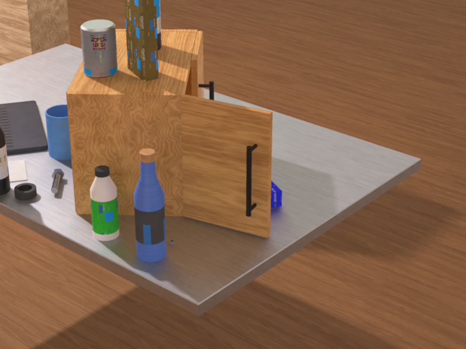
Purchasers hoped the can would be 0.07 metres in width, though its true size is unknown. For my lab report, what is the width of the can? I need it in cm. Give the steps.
Distance: about 204.6 cm
Opposite edges: (82, 49), (116, 47)
Apparent size = sqrt((116 - 82)^2 + (49 - 47)^2) = 34 px
Focal length: about 960 px
Real size = distance * apparent size / focal length = 204.6 * 34 / 960 = 7.2 cm
